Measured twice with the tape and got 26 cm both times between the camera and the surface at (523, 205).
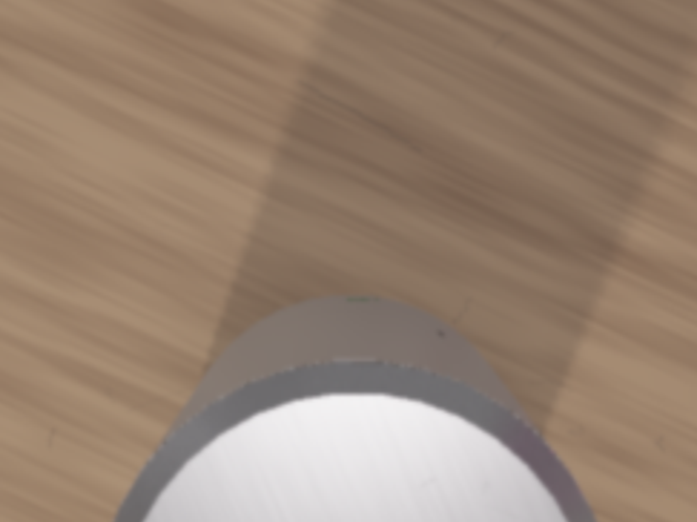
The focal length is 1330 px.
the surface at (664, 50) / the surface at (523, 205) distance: 4.1 cm.
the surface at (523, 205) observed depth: 26 cm.
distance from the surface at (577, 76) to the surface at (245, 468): 12.6 cm.
